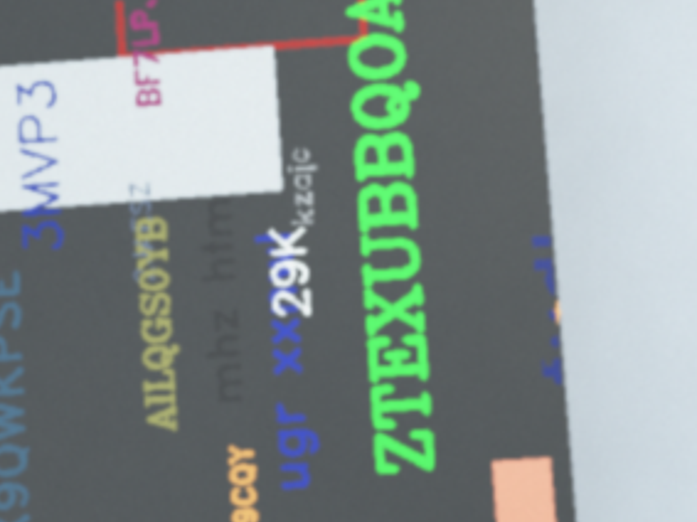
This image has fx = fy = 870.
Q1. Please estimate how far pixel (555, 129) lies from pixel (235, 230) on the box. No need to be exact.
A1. approx. 11cm

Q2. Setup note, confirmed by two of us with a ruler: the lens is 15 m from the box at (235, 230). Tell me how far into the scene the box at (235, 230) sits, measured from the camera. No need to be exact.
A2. That 15 m doesn't fit this picture. I'd estimate 15cm.

